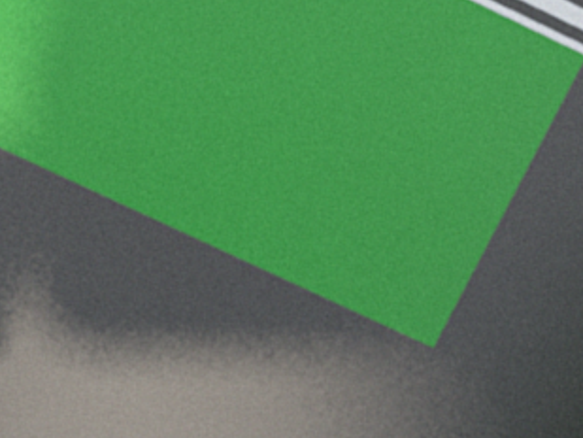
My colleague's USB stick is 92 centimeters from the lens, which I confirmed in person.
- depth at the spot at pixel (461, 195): 17 centimeters.
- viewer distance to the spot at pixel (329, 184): 16 centimeters.
